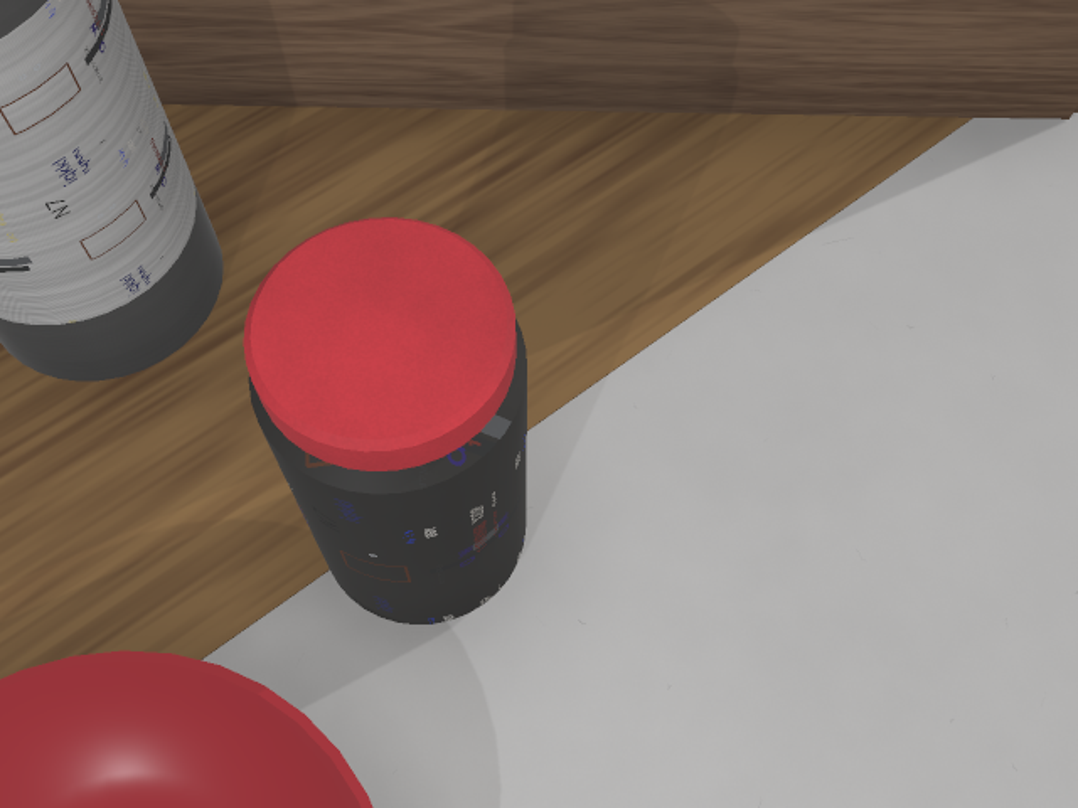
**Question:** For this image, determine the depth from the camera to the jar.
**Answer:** 247 millimetres

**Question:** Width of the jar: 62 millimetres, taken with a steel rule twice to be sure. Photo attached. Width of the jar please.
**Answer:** 62 millimetres

